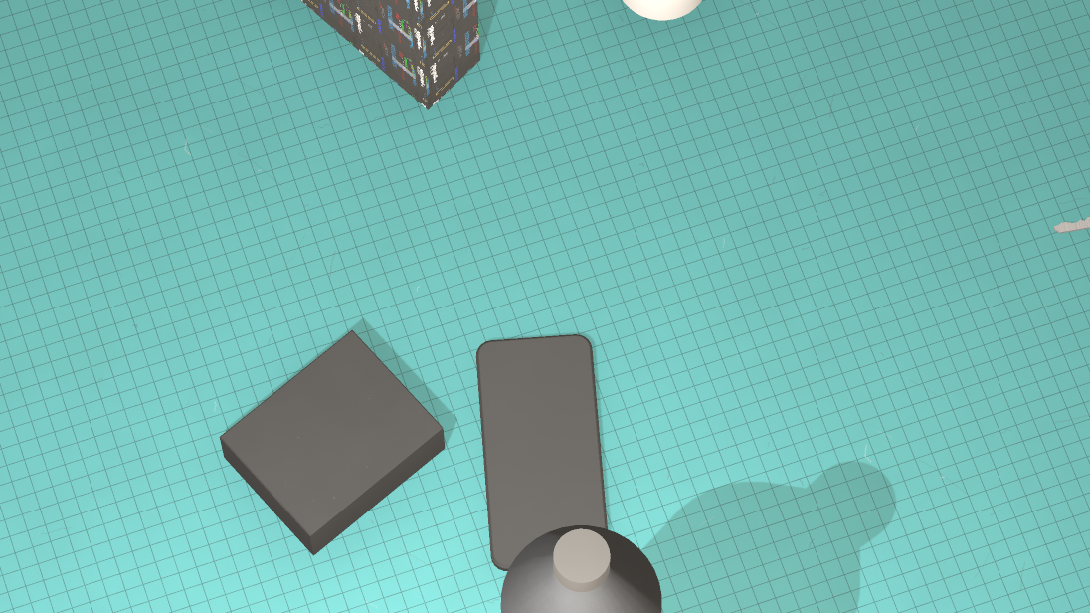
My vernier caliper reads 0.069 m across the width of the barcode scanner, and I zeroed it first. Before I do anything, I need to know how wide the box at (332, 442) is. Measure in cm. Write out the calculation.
Depth ≈ 255.3 cm
Opposite edges: (262, 499), (402, 384)
Size in pixels = sqrt((402 - 262)^2 + (499 - 384)^2) = 181 px
Focal length ≈ 4250 px
Physical size = depth * size in pixels / focal length = 255.3 * 181 / 4250 = 10.9 cm
